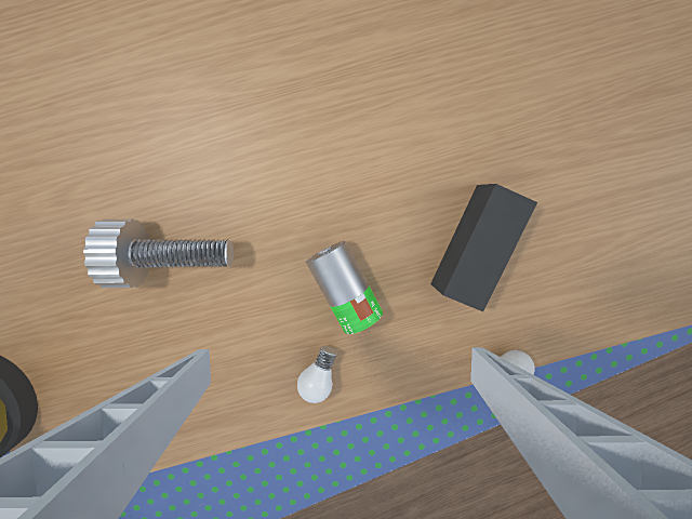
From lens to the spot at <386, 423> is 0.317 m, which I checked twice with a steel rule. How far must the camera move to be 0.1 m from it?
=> That would be 0.217 m.
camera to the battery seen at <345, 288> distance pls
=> Depth: 0.261 m.
